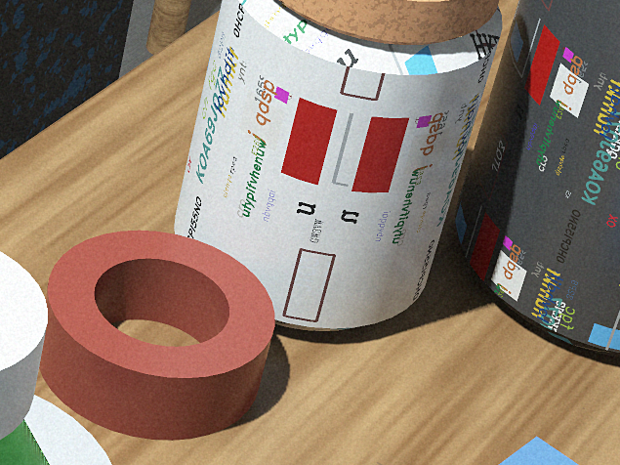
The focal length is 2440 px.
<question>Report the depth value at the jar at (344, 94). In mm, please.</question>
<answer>553 millimeters</answer>
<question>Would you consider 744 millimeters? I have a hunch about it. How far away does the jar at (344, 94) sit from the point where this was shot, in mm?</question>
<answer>553 millimeters</answer>
